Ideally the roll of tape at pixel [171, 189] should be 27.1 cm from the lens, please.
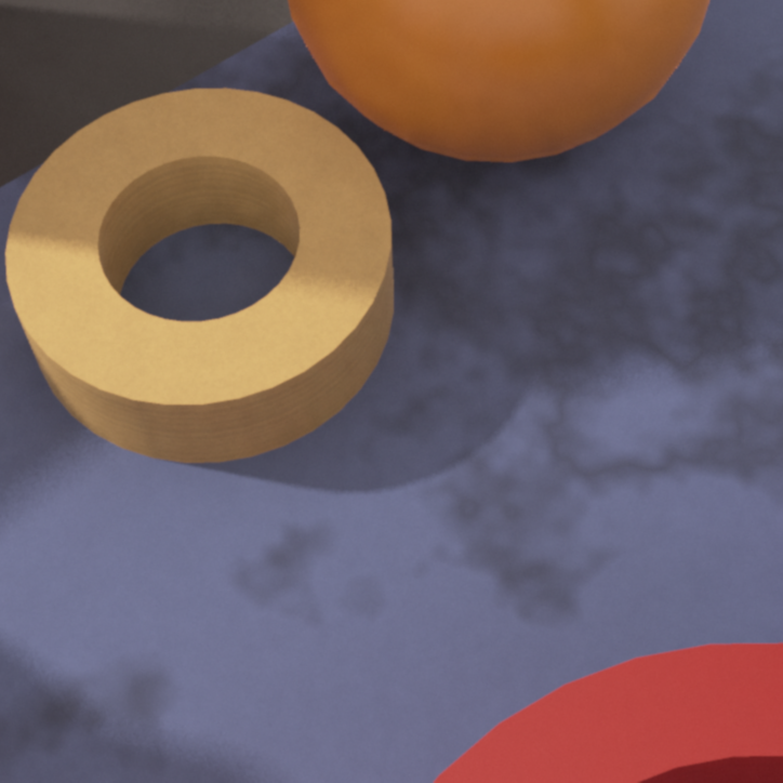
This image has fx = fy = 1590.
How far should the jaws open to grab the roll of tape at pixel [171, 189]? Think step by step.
Distance from the camera ≈ 24.7 cm
Endpoints: (26, 334), (388, 214)
Size in pixels = sqrt((388 - 26)^2 + (334 - 214)^2) = 381 px
Real size = distance from the camera * size in pixels / focal length = 24.7 * 381 / 1590 = 5.9 cm
